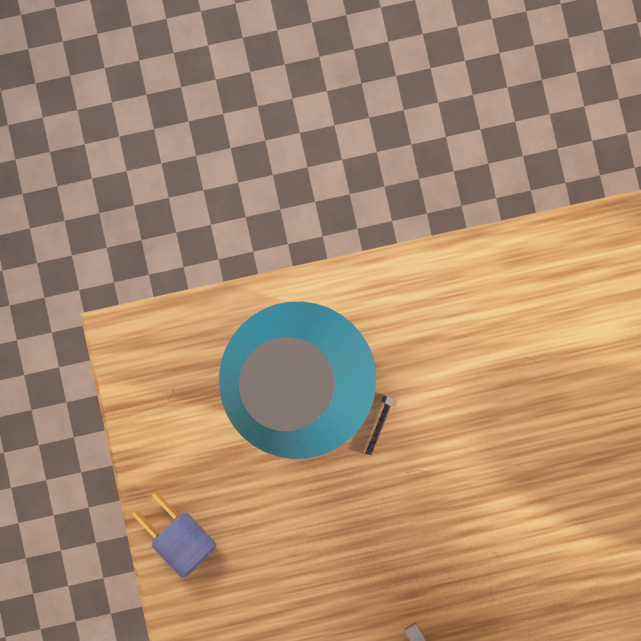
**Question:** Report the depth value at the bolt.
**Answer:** Around 466 mm.

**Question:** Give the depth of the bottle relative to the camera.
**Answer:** Around 314 mm.

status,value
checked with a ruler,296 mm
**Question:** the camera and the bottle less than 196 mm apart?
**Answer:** No.

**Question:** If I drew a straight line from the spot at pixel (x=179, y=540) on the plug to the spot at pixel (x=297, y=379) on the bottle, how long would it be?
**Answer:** Around 163 mm.

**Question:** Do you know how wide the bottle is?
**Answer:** Around 53 mm.

